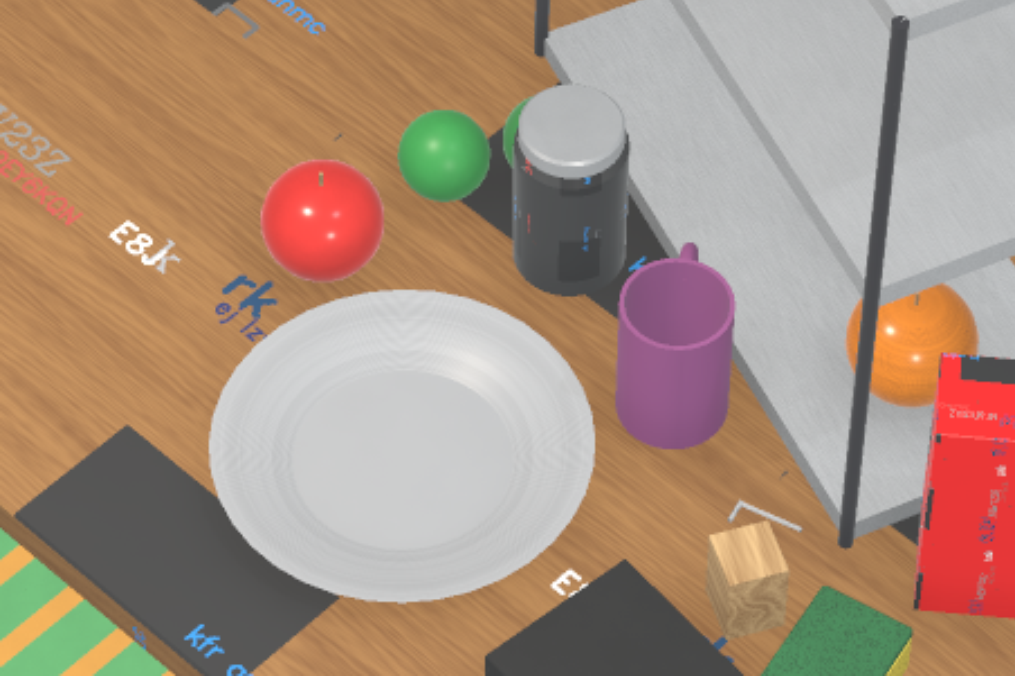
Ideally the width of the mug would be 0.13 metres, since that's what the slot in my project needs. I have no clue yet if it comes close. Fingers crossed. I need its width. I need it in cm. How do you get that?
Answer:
Depth ~ 265.8 cm
Edge pixels: (617, 343), (729, 347)
Size in pixels = sqrt((729 - 617)**2 + (347 - 343)**2) = 112 px
Focal length ~ 4580 px
Physical size = depth * size in pixels / focal length = 265.8 * 112 / 4580 = 6.5 cm
